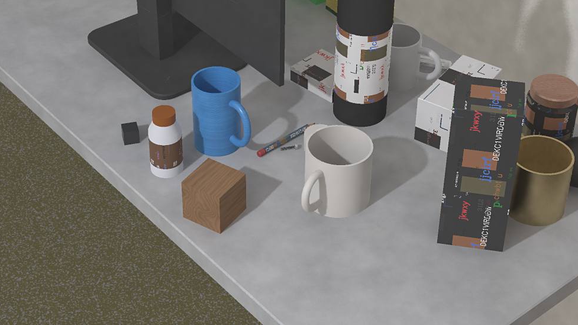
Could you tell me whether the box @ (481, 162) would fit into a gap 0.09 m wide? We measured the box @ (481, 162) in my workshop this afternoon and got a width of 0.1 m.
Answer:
No.
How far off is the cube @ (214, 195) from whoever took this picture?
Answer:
1.74 m.
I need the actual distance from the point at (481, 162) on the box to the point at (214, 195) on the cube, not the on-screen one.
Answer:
0.41 m.
